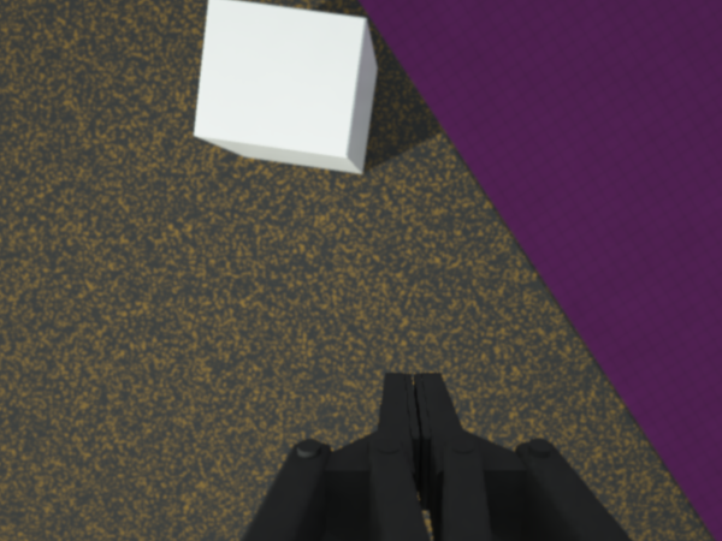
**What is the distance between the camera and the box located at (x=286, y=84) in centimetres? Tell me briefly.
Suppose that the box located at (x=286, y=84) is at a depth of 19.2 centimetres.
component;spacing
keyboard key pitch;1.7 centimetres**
The answer is 19.2 cm.

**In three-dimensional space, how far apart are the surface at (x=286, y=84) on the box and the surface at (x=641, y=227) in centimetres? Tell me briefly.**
Straight line: 89.7 cm.

